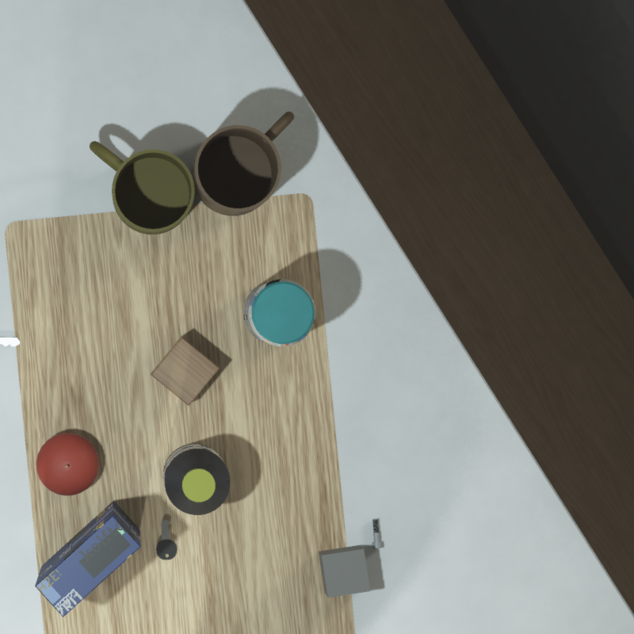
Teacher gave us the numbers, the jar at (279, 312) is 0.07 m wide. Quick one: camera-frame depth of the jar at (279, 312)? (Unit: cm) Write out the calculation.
Real size = 7.0 cm, as given
Edge pixels: (243, 312), (315, 312)
Apparent size = 315 - 243 = 72 px
Focal length ~ 2590 px
Distance = focal length * real size / apparent size = 2590 * 7.0 / 72 = 251.8 cm
